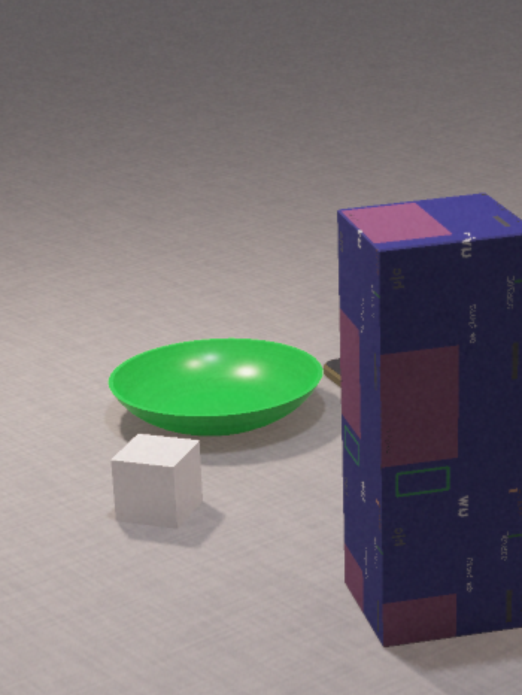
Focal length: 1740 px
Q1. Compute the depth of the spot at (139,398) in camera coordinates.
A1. 1121 millimeters

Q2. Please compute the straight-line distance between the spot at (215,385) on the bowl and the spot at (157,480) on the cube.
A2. 202 millimeters

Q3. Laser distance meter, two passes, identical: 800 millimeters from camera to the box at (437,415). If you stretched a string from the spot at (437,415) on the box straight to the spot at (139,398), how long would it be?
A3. 360 millimeters

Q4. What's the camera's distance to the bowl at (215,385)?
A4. 1155 millimeters

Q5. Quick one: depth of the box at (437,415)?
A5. 800 millimeters

